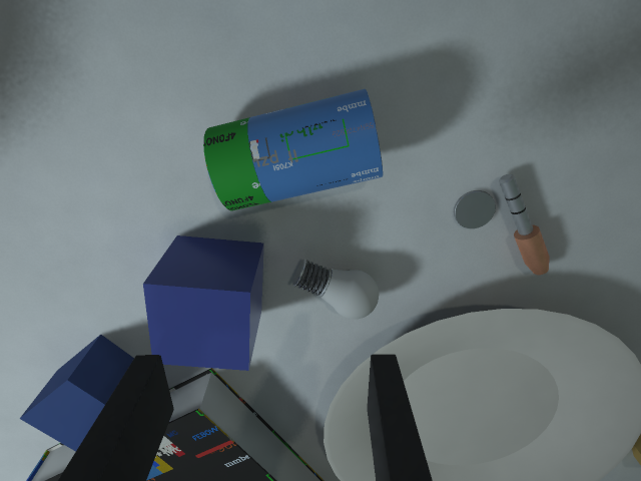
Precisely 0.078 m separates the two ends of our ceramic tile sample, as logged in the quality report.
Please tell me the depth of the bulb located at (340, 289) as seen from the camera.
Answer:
0.182 m
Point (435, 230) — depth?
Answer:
0.19 m
